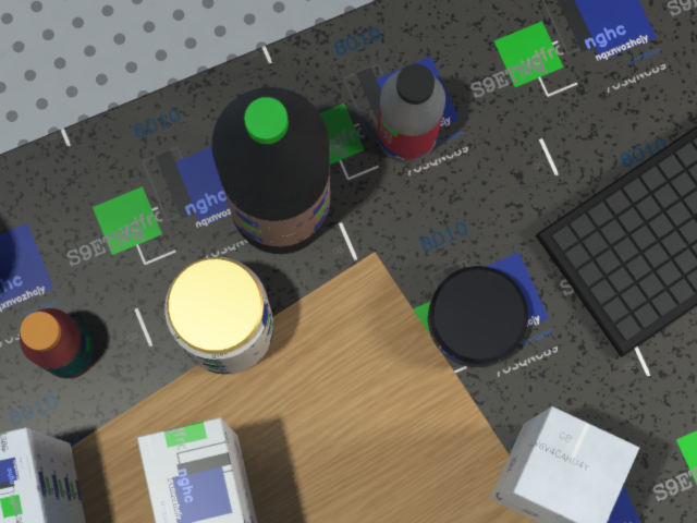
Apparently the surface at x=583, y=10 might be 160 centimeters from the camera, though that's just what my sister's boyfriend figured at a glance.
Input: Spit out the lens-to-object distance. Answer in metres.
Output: Roughly 1.52 m.
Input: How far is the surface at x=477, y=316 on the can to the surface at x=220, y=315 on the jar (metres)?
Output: Roughly 0.24 m in a straight line.
